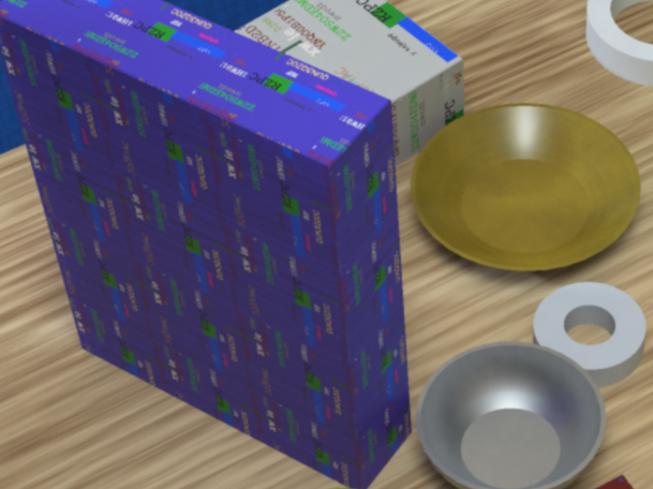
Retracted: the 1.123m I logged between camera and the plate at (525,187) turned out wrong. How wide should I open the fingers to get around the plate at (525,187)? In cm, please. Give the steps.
Depth ≈ 121.2 cm
Endpoints: (411, 187), (640, 187)
Apparent size = 640 − 411 = 229 px
Focal length ≈ 1860 px
True size = depth × apparent size ÷ focal length = 121.2 × 229 ÷ 1860 = 14.9 cm
